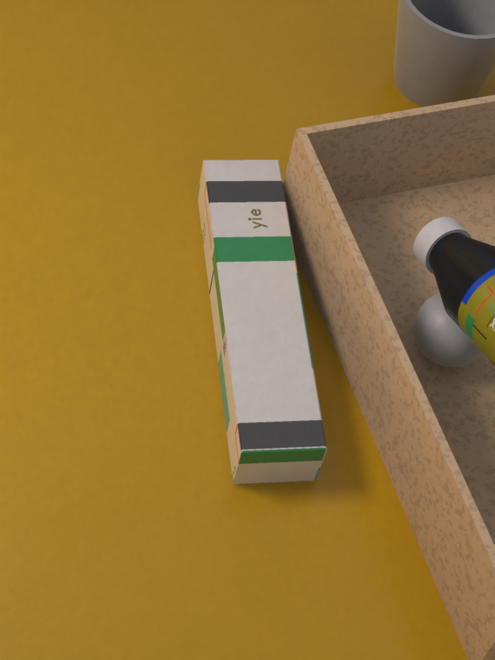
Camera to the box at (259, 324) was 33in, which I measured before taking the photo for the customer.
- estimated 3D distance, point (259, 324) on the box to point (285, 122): 7.7in.
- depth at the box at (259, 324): 33in.
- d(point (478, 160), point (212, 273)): 8in.
